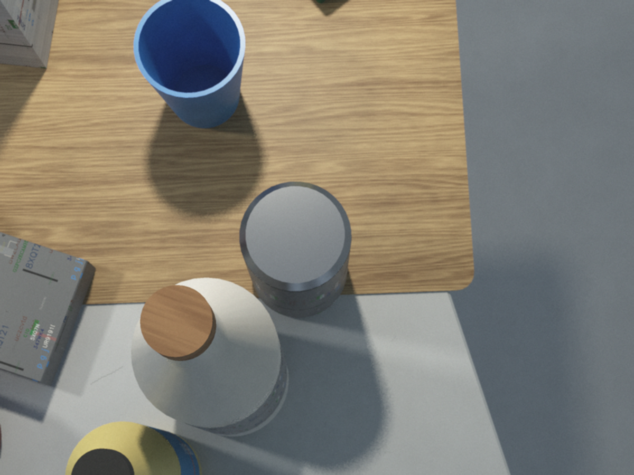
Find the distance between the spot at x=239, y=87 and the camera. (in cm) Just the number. 74.8
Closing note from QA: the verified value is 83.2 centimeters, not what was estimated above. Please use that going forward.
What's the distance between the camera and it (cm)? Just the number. 83.2
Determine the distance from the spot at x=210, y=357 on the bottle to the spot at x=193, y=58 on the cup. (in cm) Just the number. 37.8
